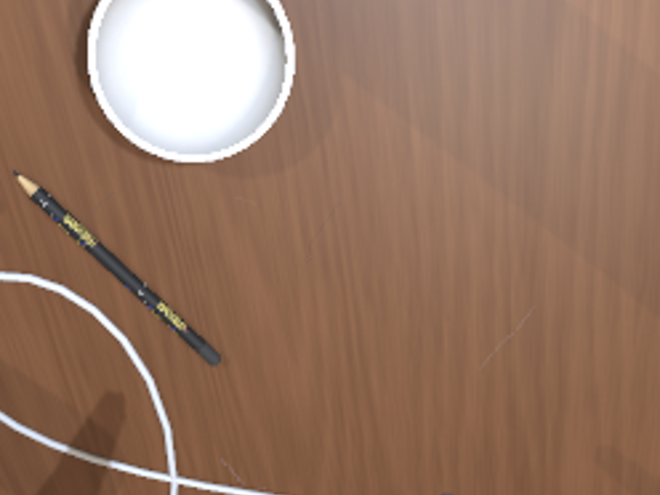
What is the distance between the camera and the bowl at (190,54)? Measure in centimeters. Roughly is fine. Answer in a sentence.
I'd estimate 34cm.
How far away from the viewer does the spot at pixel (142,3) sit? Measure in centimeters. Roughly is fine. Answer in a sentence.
That's 33cm.
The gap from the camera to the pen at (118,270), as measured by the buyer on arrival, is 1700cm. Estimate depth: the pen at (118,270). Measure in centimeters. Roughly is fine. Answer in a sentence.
It looks closer to 37cm, so I'd double-check that 1700cm.
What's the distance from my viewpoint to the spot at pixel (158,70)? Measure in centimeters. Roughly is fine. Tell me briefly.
About 34cm from the camera.
